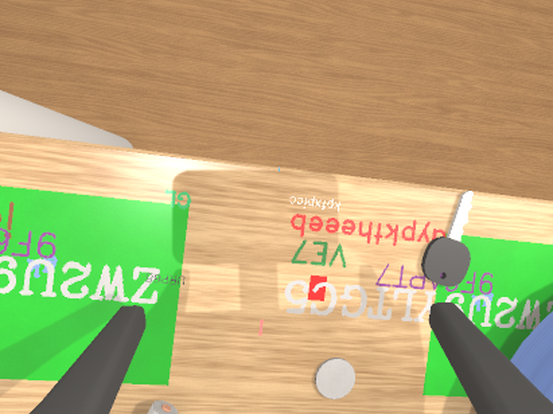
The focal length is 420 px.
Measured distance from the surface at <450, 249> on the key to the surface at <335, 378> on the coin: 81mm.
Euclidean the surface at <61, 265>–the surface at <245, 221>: 79mm
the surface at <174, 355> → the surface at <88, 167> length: 89mm
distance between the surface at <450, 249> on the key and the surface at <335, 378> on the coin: 81mm
